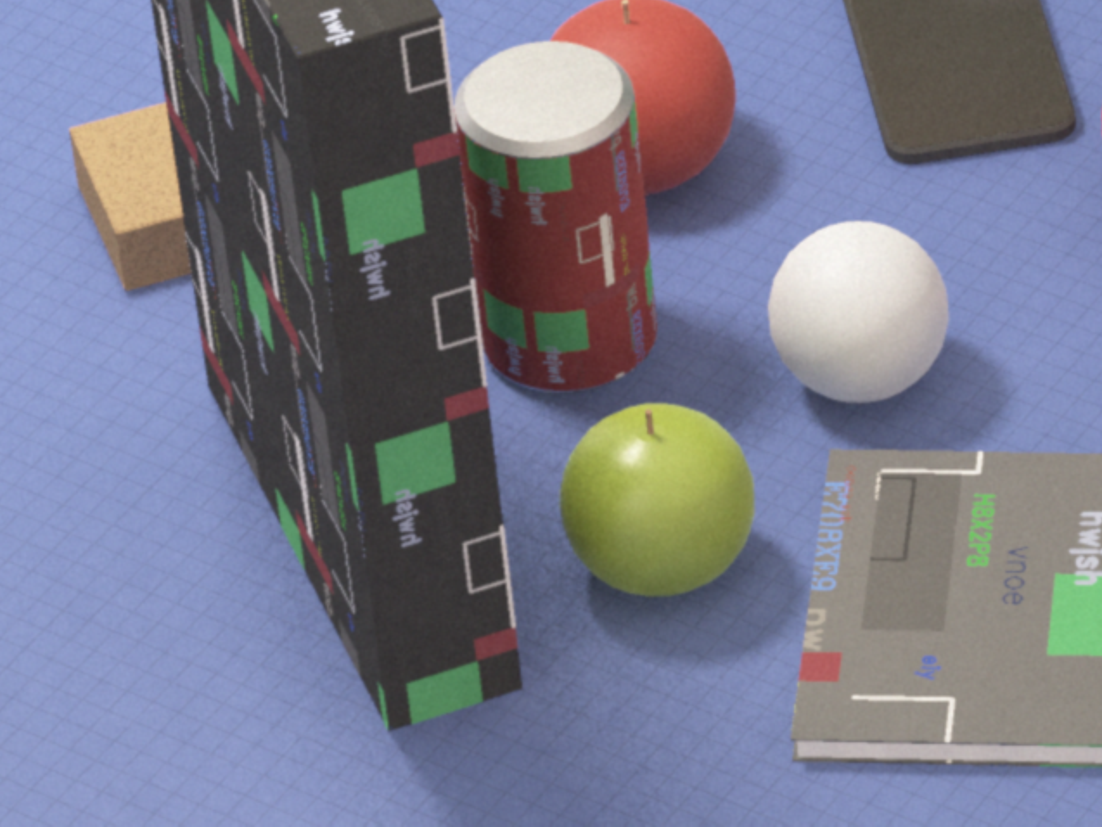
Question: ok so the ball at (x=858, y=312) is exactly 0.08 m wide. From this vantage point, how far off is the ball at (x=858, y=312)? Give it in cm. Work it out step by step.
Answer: Physical span: about 8.0 cm (your figure)
Edges: (768, 312), (947, 312)
Span in pixels = 947 - 768 = 179 px
Focal length: about 7800 px
Depth = focal length * physical span / span in pixels = 7800 * 8.0 / 179 = 348.6 cm
